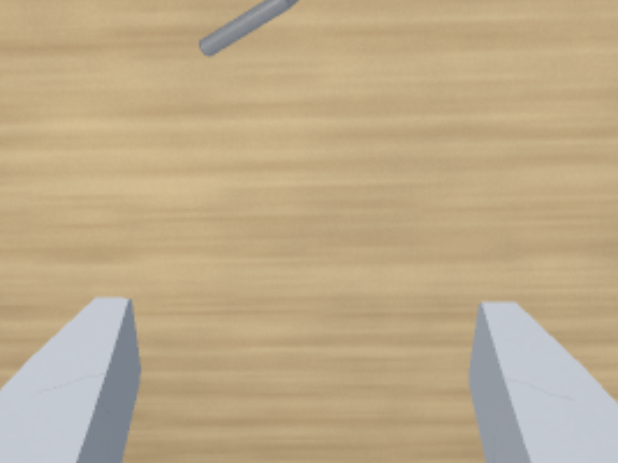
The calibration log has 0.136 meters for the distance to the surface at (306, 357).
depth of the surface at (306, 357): 0.136 meters.
